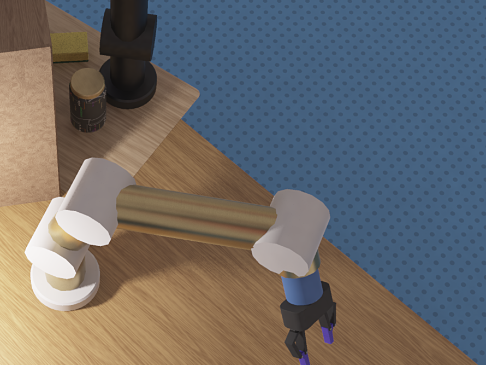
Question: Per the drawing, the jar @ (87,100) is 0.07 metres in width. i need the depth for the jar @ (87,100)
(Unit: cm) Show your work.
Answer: Physical size ≈ 7.0 cm (from the question)
Opposite edges: (69, 100), (105, 100)
Apparent size = 105 - 69 = 36 px
Focal length ≈ 1300 px
Distance = focal length * physical size / apparent size = 1300 * 7.0 / 36 = 252.8 cm
